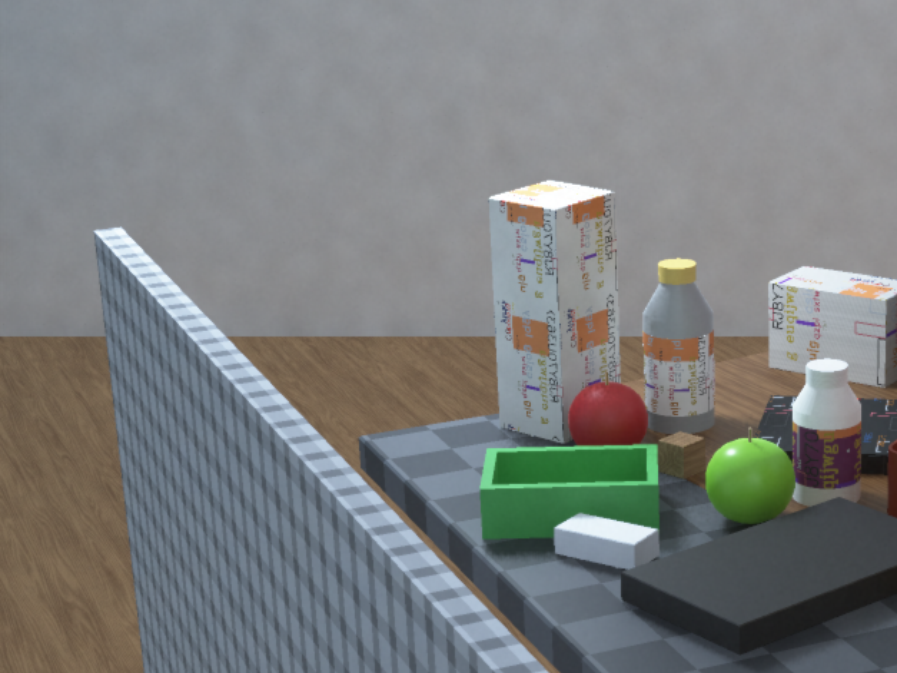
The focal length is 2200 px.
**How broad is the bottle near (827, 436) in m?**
0.05

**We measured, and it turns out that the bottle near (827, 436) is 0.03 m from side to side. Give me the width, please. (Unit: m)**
0.03

